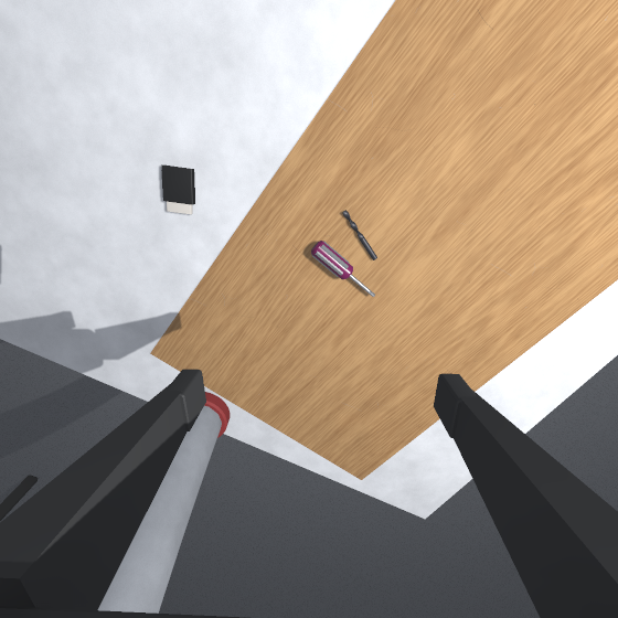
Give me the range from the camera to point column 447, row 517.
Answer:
170.8 centimeters
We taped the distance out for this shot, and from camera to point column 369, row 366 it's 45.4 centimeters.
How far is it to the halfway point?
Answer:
22.7 centimeters
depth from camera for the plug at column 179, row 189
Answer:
34.8 centimeters
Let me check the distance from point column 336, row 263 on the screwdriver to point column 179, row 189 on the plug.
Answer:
20.6 centimeters
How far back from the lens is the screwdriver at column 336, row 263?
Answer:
36.8 centimeters
